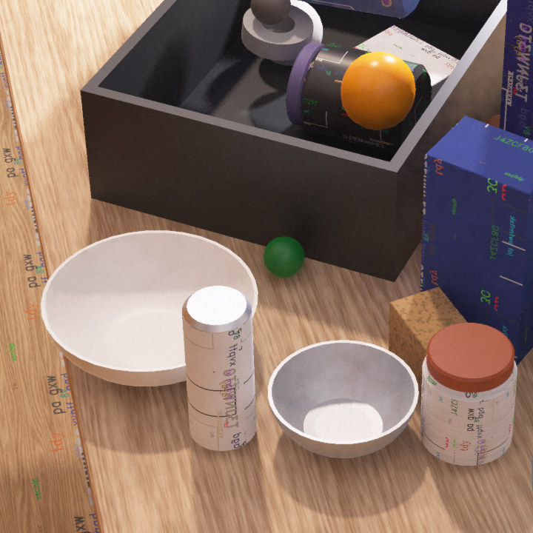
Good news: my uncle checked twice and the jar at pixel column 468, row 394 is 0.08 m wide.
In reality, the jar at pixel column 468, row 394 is 0.08 m wide.
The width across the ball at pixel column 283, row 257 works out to 0.04 m.
